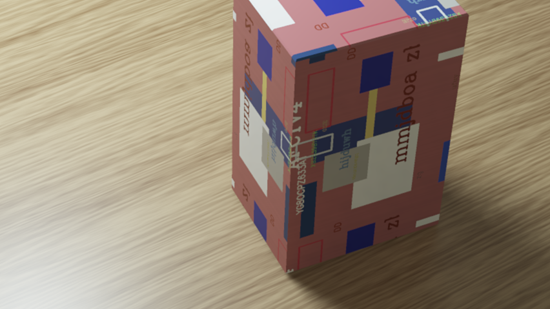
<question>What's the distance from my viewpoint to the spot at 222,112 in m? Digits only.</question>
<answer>0.736</answer>
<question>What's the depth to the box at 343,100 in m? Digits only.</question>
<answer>0.595</answer>
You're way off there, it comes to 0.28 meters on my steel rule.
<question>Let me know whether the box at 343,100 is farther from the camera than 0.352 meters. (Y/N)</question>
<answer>N.</answer>
